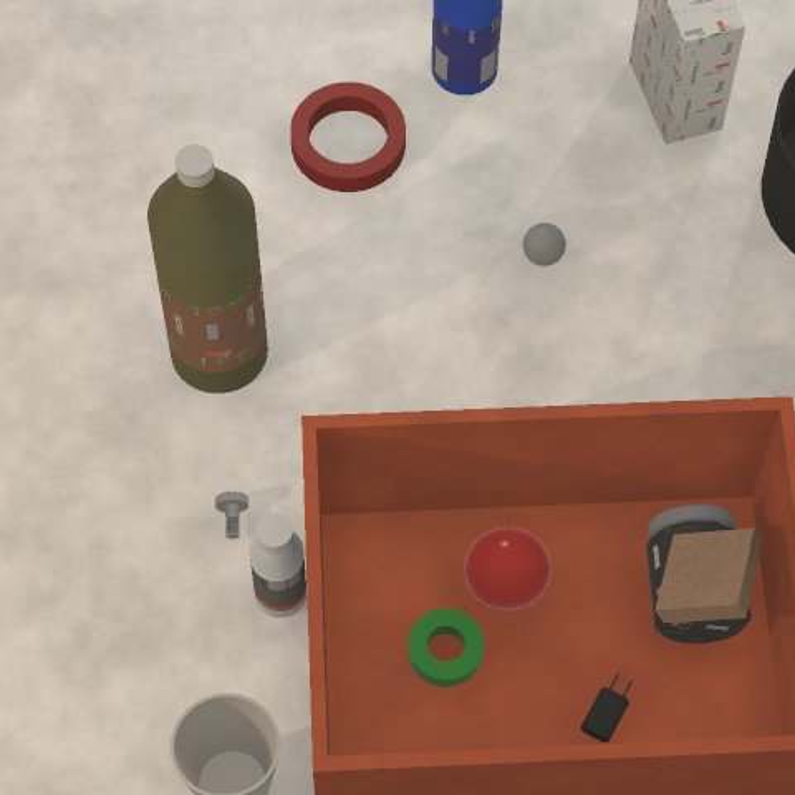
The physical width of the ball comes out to 0.04 meters.
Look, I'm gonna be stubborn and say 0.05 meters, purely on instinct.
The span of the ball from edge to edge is 0.04 meters.
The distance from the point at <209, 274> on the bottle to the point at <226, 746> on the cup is 0.39 meters.
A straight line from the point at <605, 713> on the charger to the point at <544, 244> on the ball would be 0.44 meters long.
